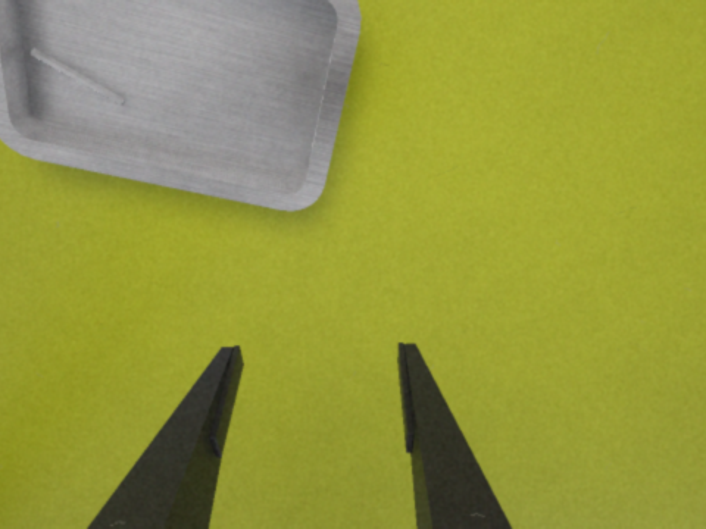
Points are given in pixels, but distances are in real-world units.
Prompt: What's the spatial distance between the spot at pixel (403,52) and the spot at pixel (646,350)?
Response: approx. 20.9 centimeters

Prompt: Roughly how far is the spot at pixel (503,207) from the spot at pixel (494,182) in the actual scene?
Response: approx. 1.3 centimeters

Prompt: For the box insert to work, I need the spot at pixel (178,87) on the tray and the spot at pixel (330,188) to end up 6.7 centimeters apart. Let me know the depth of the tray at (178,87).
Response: approx. 18.2 centimeters

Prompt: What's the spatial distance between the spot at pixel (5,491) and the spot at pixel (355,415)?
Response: approx. 23.9 centimeters

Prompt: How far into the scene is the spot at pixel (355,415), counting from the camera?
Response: approx. 29.1 centimeters

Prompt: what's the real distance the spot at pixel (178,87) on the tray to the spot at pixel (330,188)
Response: approx. 6.9 centimeters

